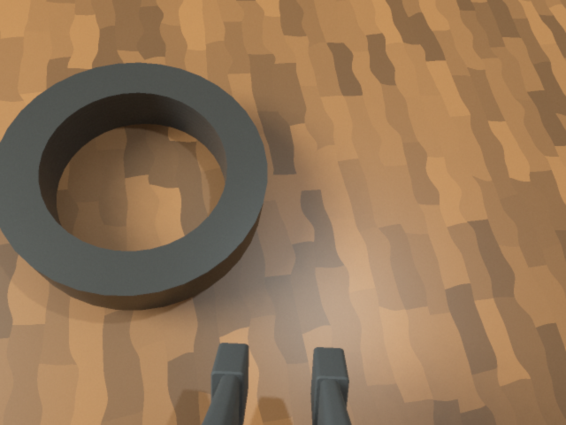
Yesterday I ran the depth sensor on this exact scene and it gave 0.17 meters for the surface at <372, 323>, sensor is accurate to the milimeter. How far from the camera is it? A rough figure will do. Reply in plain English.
The depth is 0.17 meters.
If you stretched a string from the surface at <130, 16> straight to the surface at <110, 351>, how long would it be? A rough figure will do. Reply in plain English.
It comes to 0.15 meters.
